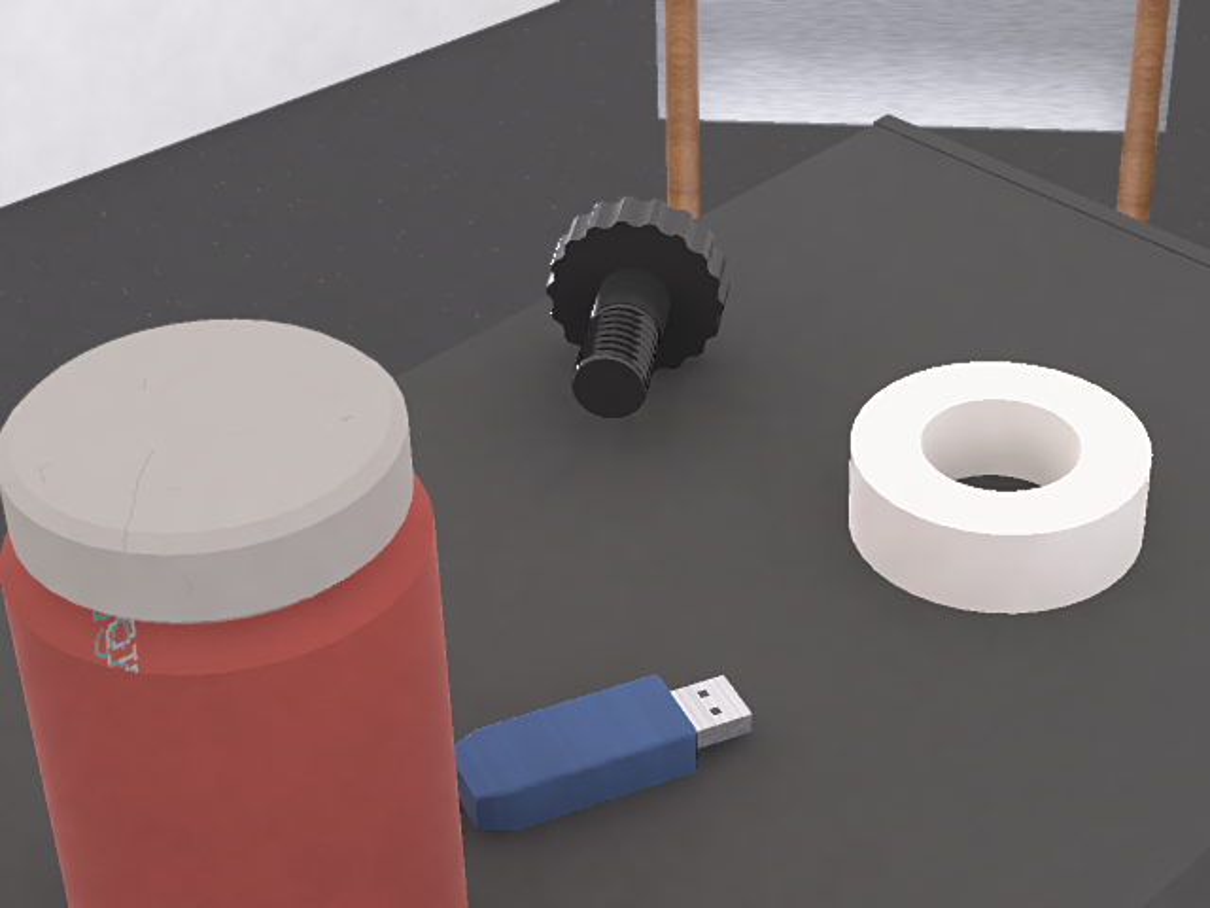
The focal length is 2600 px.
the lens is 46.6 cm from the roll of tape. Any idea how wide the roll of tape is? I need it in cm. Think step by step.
Depth = 46.6 cm (your figure)
Opposite edges: (849, 487), (1146, 487)
Size in pixels = 1146 - 849 = 297 px
Actual size = depth * size in pixels / focal length = 46.6 * 297 / 2600 = 5.3 cm
